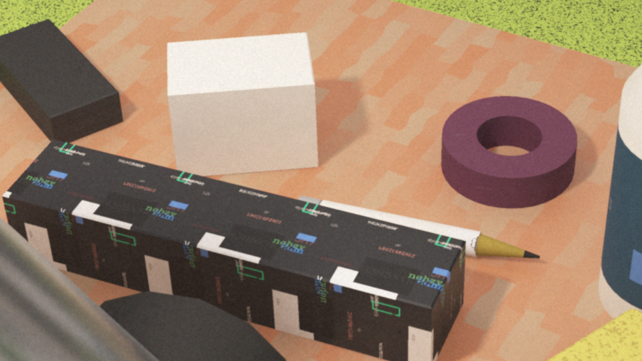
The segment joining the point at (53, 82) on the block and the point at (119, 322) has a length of 10.3 inches.
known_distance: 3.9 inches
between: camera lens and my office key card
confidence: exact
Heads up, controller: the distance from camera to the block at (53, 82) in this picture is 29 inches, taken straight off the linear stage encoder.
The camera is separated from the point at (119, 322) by 20 inches.
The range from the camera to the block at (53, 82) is 29 inches.
